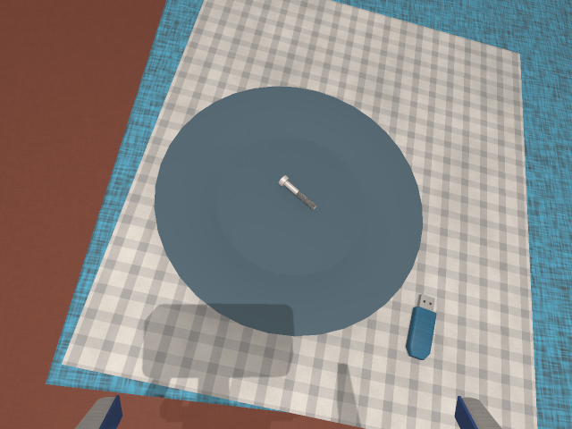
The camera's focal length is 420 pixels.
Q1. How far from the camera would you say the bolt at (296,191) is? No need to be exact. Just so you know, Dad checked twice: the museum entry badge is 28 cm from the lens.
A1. About 36 cm.

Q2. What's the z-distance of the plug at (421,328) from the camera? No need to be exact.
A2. I'd say 33 cm.

